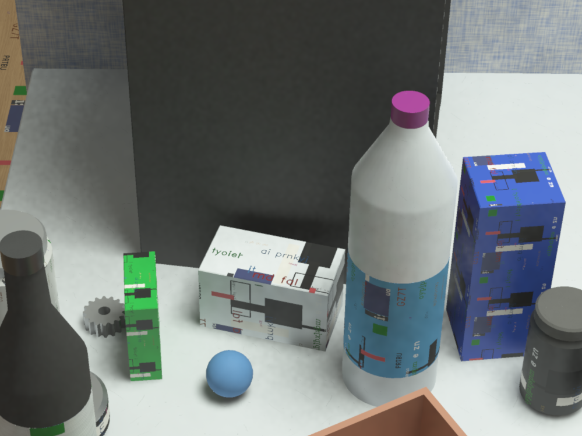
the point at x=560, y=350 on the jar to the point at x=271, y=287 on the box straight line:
1 ft
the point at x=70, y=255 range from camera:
5 ft
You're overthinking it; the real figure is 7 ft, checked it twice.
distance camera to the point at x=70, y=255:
7 ft
